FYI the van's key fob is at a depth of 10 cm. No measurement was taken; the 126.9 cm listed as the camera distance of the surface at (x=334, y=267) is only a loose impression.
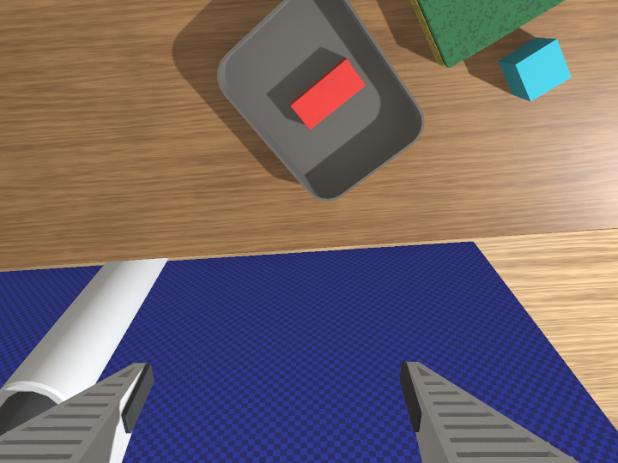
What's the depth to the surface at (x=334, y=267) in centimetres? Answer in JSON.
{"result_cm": 106.8}
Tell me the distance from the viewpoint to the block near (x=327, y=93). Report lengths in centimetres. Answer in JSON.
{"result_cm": 34.6}
